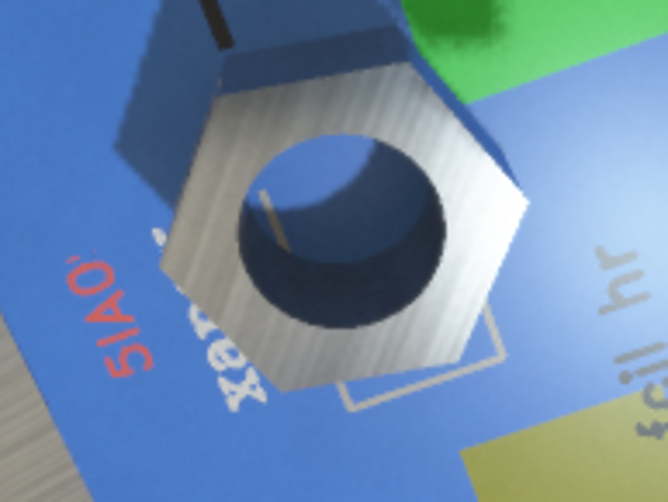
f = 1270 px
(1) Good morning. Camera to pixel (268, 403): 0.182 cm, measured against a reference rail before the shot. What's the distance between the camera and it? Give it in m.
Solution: About 0.182 m, going by the photo. Is 0.182 cm a typo?
